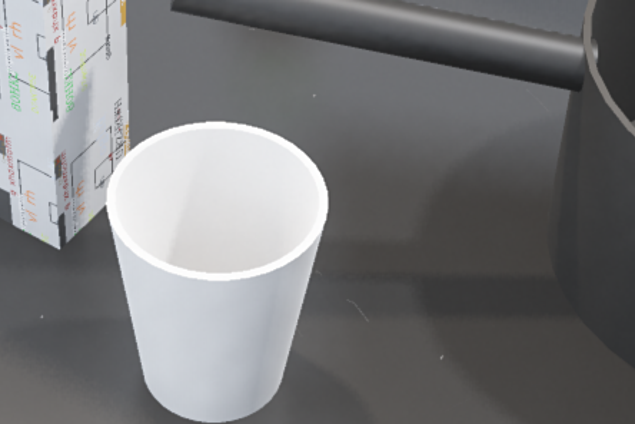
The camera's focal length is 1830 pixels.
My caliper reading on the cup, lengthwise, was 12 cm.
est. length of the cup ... 12 cm
